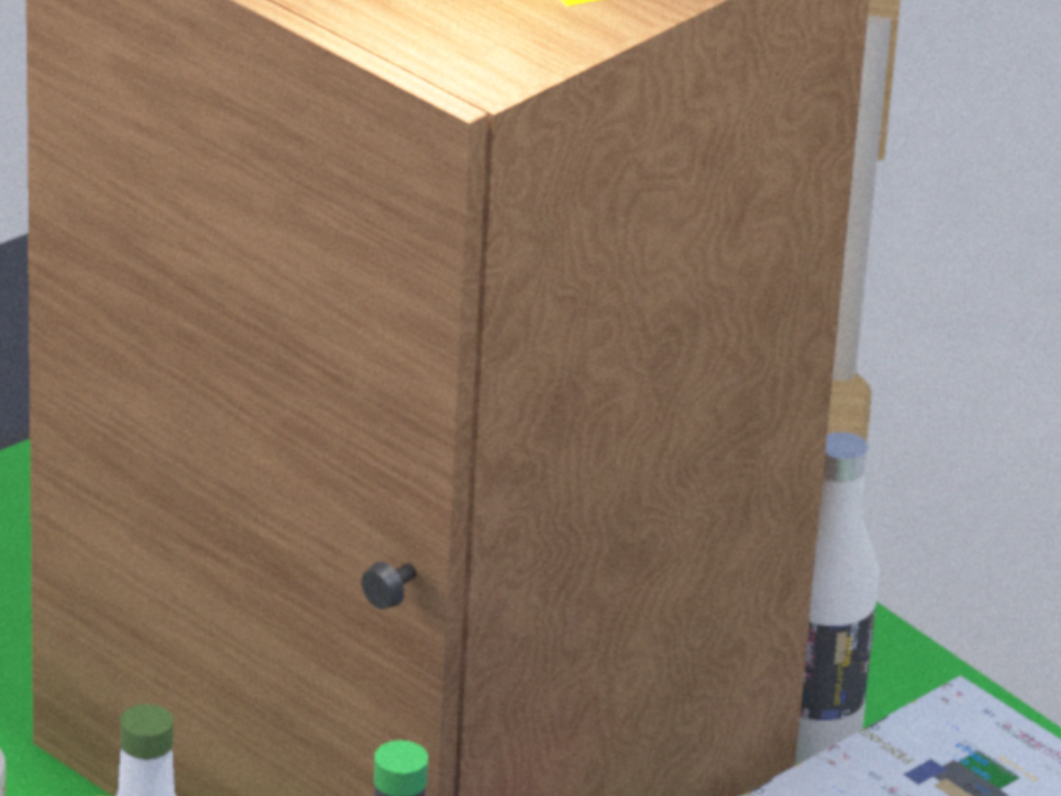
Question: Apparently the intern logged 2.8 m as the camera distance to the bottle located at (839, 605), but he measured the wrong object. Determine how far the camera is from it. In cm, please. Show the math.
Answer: Actual size ~ 4.2 cm
Opposite edges: (812, 598), (875, 604)
Size in pixels = sqrt((875 - 812)**2 + (604 - 598)**2) = 63 px
Focal length ~ 4990 px
Distance = focal length * actual size / size in pixels = 4990 * 4.2 / 63 = 332.7 cm
